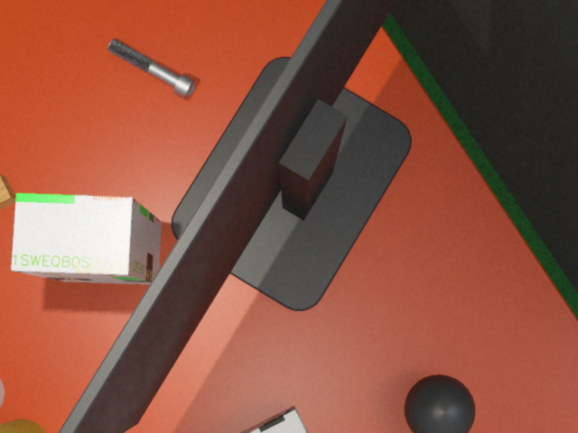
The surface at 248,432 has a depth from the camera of 92.2 cm.
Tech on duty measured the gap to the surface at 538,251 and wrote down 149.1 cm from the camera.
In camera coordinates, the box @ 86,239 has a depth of 75 cm.
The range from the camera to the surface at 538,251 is 149.1 cm.
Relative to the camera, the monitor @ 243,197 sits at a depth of 60.2 cm.
